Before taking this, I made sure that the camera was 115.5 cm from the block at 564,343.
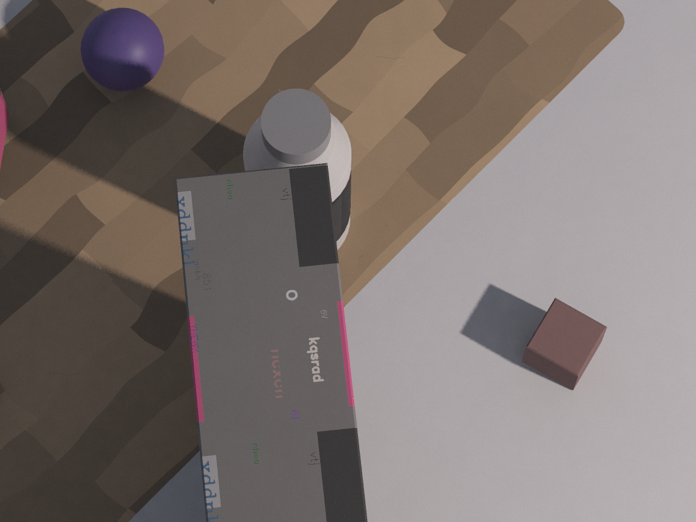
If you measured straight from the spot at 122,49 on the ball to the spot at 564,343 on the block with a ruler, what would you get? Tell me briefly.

Straight line: 24.4 cm.

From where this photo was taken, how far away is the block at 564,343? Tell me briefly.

Depth: 115.5 cm.

